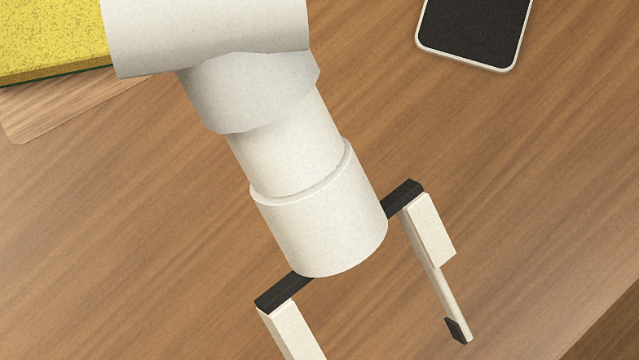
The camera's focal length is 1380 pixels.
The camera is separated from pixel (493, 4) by 40.6 inches.
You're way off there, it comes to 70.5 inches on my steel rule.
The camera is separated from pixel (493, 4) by 70.5 inches.
